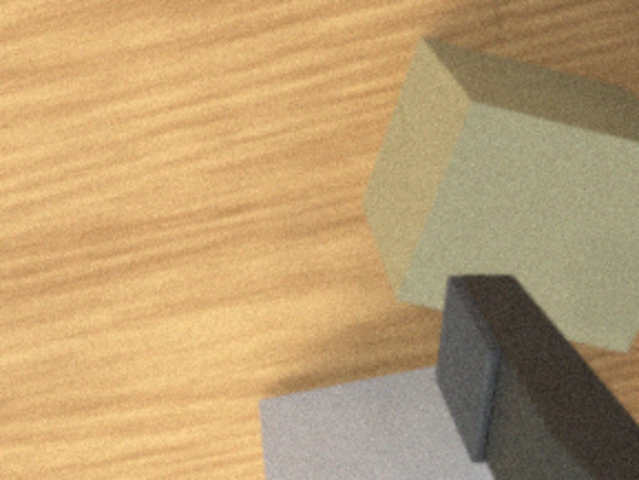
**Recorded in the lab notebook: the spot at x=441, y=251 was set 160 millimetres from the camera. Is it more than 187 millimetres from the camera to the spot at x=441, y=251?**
no

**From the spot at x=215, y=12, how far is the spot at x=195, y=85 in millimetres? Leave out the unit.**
15

